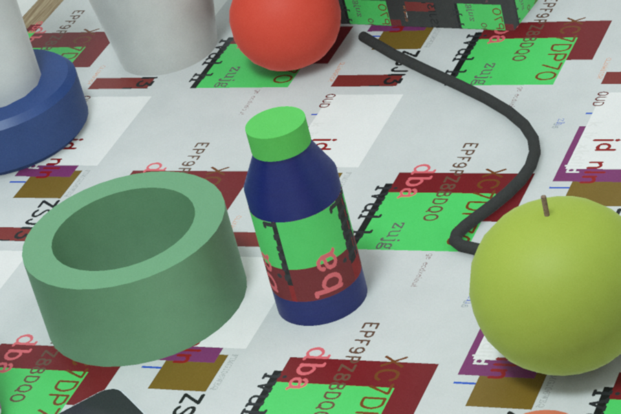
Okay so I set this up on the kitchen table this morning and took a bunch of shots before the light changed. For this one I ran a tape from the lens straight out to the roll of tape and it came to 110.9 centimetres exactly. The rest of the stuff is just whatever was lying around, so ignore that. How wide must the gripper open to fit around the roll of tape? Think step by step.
Depth = 110.9 cm (your figure)
Opposite edges: (37, 302), (234, 236)
Span in the image = √((234 - 37)² + (302 - 236)²) = 208 px
Focal length ≈ 2180 px
True span = depth · span in the image / focal length = 110.9 · 208 / 2180 = 10.6 cm
